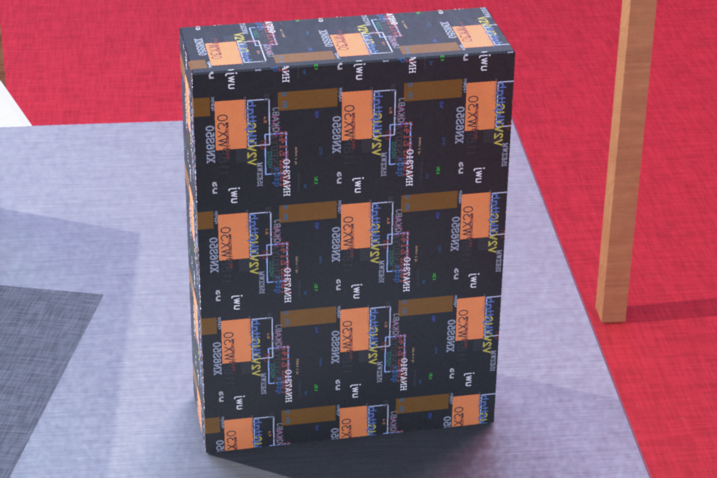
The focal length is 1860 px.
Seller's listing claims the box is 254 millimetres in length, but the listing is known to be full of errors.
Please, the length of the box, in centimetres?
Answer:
22.3
